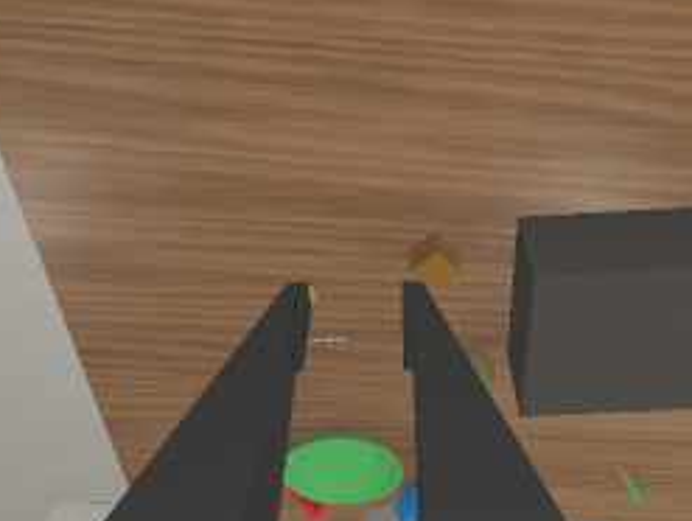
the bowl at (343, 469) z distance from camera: 64 centimeters
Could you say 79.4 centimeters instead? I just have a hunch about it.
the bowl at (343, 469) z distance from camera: 64 centimeters
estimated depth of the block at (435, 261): 42.1 centimeters
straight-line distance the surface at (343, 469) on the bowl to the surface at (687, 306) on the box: 39.1 centimeters
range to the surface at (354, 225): 43.7 centimeters
